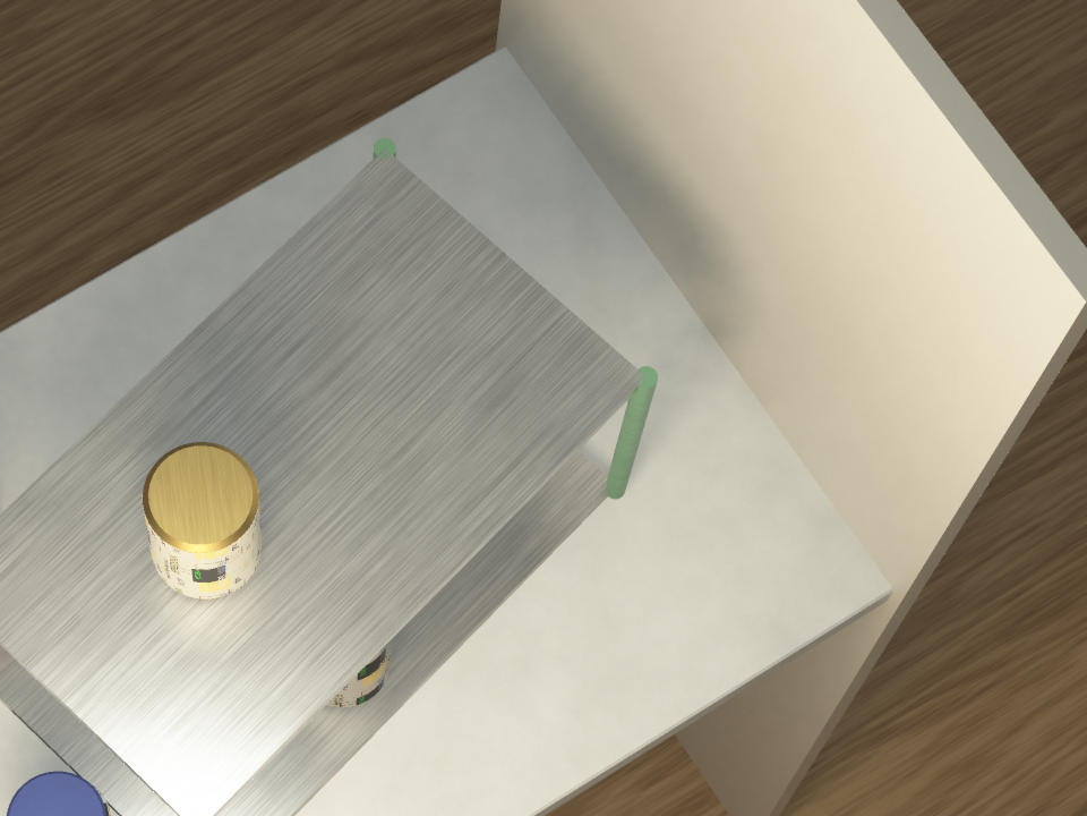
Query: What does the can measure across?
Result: about 0.07 m
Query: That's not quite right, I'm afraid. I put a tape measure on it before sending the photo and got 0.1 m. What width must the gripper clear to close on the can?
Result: 0.1 m
